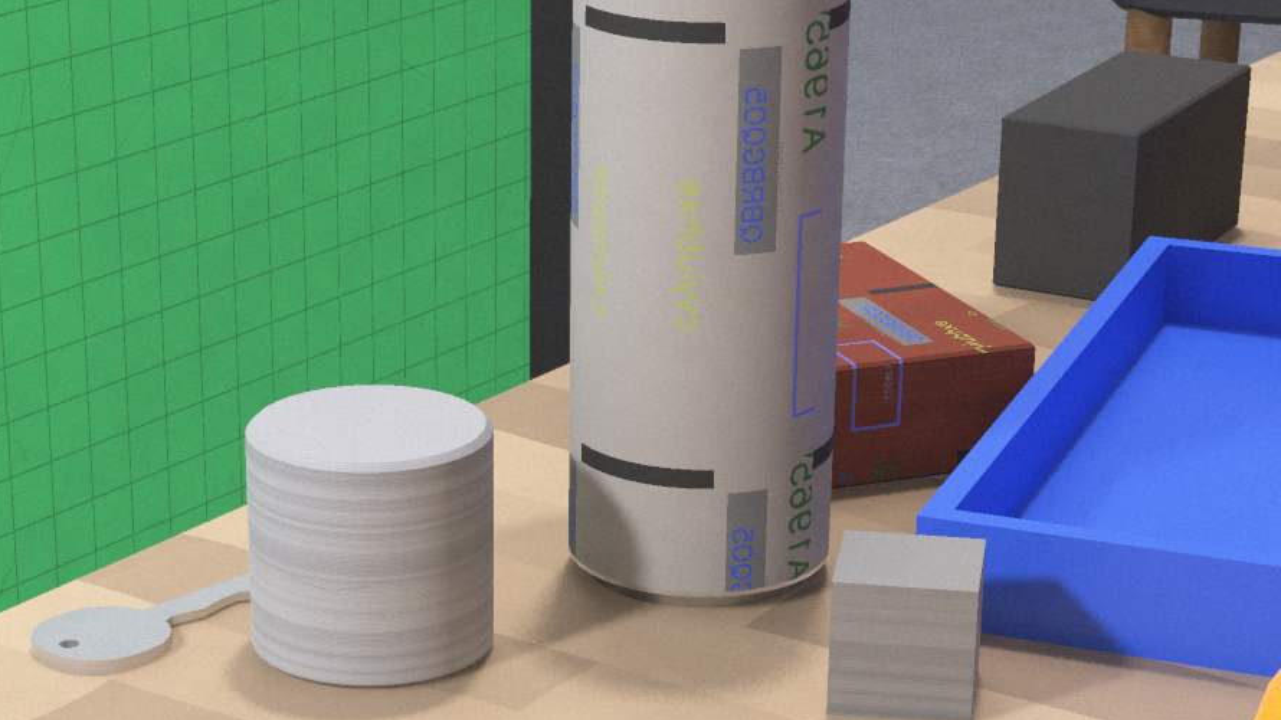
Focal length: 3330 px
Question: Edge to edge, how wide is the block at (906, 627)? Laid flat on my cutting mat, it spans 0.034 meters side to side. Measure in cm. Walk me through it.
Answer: Actual span = 3.4 cm (your figure)
No estimate is needed, so the answer is 3.4 cm.
